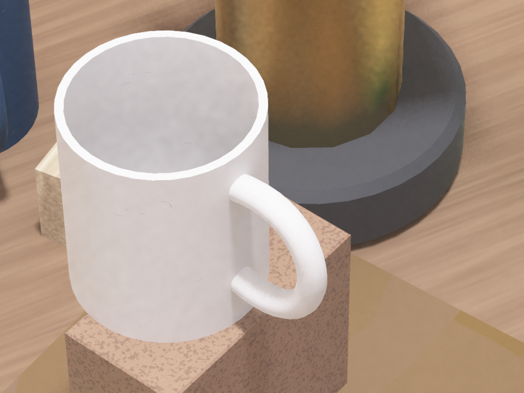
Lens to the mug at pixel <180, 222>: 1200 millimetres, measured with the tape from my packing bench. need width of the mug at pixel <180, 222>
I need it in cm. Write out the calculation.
Depth ≈ 120.0 cm (your figure)
Endpoints: (63, 207), (268, 165)
Size in the image = √((268 − 63)² + (207 − 165)²) = 209 px
Focal length ≈ 2580 px
Actual size = depth × size in the image ÷ focal length = 120.0 × 209 ÷ 2580 = 9.7 cm
